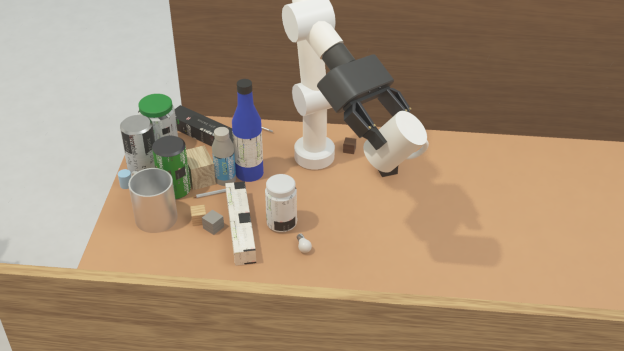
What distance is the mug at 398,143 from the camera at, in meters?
Depth: 1.375 meters.
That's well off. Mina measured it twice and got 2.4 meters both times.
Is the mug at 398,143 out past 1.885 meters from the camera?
yes
